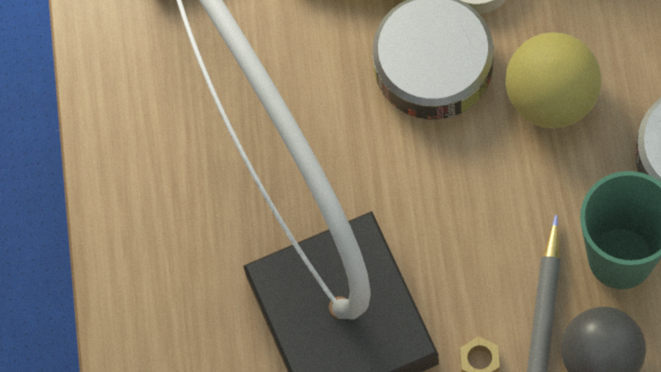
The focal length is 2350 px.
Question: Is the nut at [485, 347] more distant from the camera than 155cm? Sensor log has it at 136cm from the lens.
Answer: no

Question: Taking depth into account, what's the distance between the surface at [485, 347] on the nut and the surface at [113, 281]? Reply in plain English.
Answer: The distance from the surface at [485, 347] on the nut to the surface at [113, 281] is 22cm.

